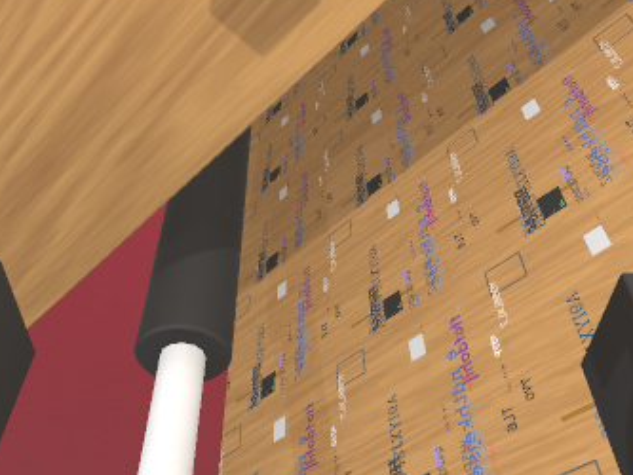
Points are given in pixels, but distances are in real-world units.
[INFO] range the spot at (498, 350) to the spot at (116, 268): 138.2 cm
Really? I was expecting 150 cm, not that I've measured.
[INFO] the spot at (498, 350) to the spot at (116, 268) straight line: 138.2 cm
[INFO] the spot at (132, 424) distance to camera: 226.7 cm
